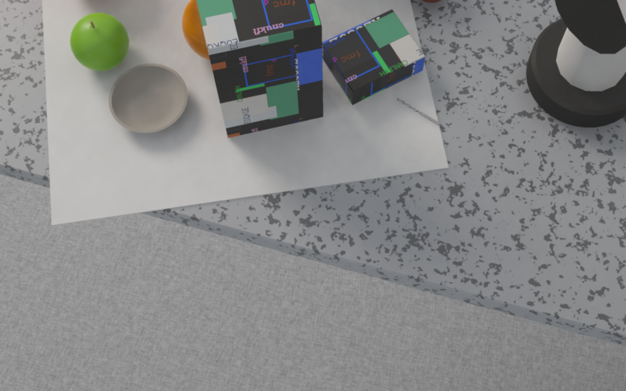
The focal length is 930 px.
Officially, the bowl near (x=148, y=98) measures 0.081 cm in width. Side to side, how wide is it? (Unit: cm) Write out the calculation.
0.081 cm can't be right, so I'll go by the picture.
Distance from the camera ≈ 96.0 cm
Edges: (109, 98), (187, 98)
Size in the image = 187 - 109 = 78 px
True size = distance from the camera × size in the image / focal length = 96.0 × 78 / 930 = 8.1 cm
